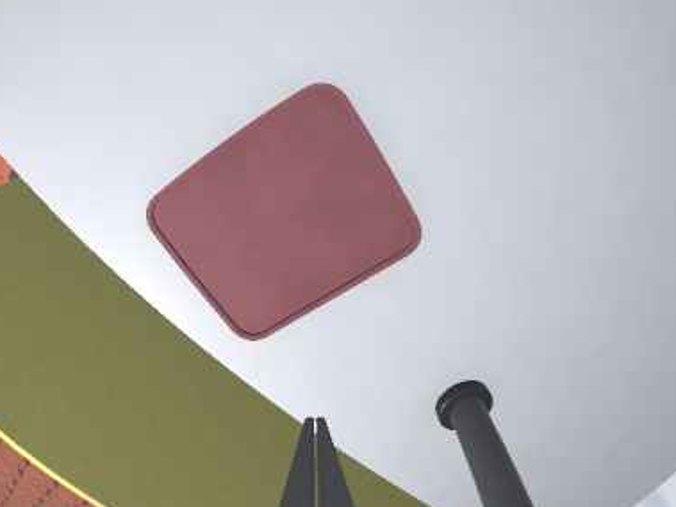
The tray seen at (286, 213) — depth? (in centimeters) 40.9
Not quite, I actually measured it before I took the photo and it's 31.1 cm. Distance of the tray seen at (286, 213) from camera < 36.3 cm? Yes.
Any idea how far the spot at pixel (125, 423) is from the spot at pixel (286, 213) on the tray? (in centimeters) 40.2
